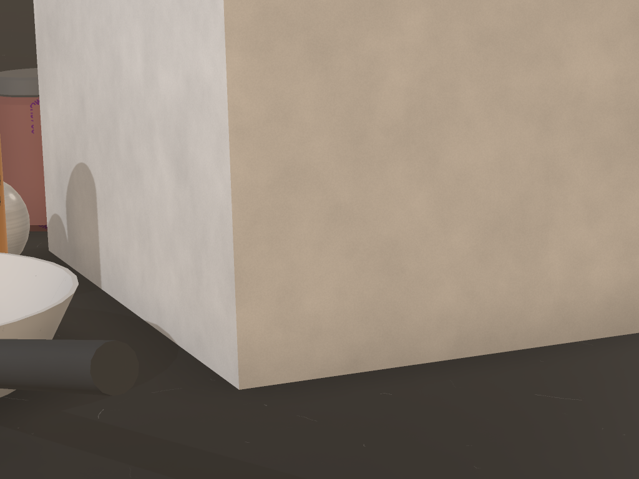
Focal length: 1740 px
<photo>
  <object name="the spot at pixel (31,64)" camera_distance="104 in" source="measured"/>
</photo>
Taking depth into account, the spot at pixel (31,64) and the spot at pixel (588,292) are 71.2 in apart.
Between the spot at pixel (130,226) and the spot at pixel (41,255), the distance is 8.2 in.
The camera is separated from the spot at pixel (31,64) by 104 in.
